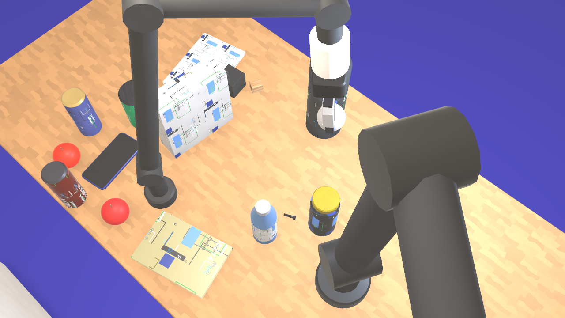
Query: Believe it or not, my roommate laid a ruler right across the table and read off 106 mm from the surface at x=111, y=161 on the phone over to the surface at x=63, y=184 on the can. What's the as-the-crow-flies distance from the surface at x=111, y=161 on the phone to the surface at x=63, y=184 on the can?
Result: 106 mm.
